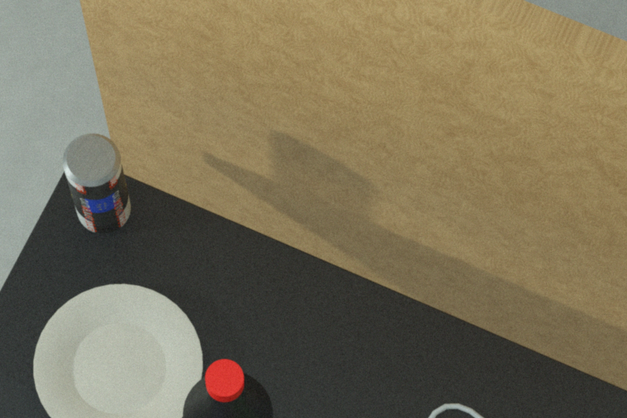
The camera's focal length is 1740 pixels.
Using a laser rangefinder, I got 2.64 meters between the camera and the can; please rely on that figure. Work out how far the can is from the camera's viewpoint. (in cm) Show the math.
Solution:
Distance = 264.0 cm, as given
So the depth is 264.0 cm.
